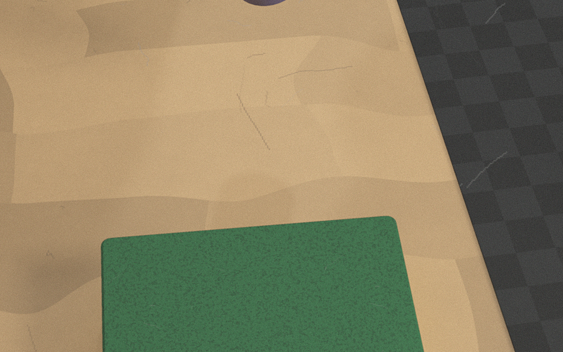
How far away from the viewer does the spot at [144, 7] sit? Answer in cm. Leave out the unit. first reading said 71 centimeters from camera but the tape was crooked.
60.1
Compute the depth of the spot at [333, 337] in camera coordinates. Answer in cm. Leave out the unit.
44
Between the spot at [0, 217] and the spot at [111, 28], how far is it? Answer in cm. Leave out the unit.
12.2
